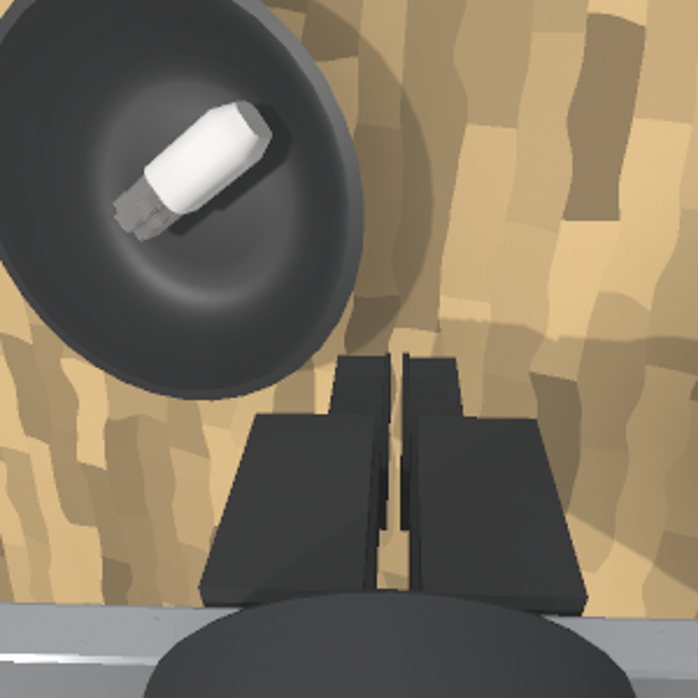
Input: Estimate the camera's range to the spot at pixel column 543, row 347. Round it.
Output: ~5 inches.
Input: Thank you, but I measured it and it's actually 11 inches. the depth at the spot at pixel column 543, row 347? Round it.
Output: 11 inches.
